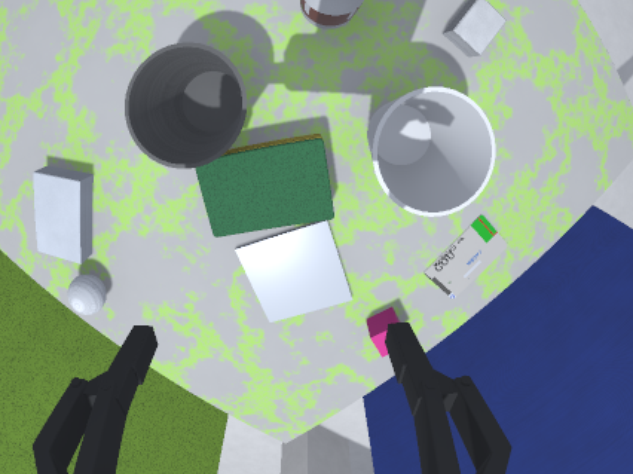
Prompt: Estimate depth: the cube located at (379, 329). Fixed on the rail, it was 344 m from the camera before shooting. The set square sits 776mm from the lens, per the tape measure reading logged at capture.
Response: Roughly 344mm. The 344 m figure must have the wrong number or unit.

